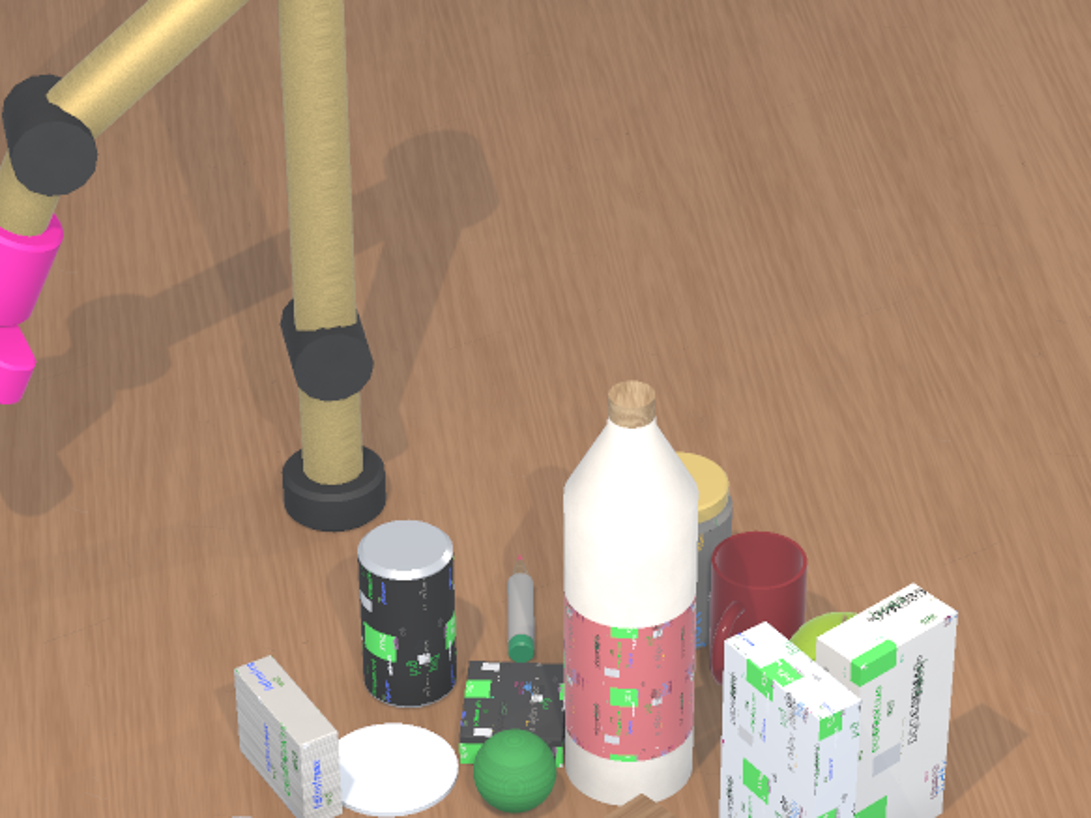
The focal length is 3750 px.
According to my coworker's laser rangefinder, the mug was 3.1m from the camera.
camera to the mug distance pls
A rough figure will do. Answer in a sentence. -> The mug is at a depth of 3.1m.
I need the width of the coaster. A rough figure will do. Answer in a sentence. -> The width across the coaster works out to 0.1m.
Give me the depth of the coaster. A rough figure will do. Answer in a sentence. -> The camera sees the coaster at a depth of 3.1m.
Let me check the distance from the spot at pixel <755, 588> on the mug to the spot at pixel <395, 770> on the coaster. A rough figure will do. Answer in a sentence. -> The distance from the spot at pixel <755, 588> on the mug to the spot at pixel <395, 770> on the coaster is 0.3m.
